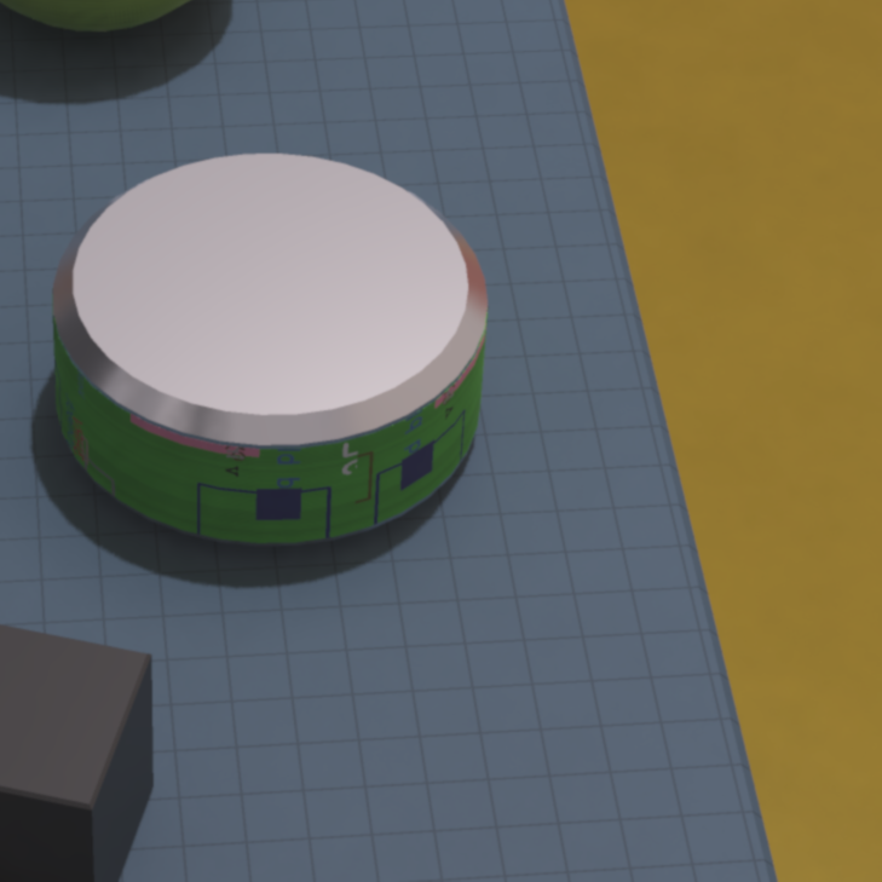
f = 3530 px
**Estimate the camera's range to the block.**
Around 59.3 cm.

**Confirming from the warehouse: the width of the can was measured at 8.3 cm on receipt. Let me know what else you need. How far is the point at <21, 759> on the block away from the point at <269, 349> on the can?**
Around 11.3 cm.

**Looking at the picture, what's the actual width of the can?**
8.3 cm.

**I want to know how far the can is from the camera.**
Around 67.4 cm.

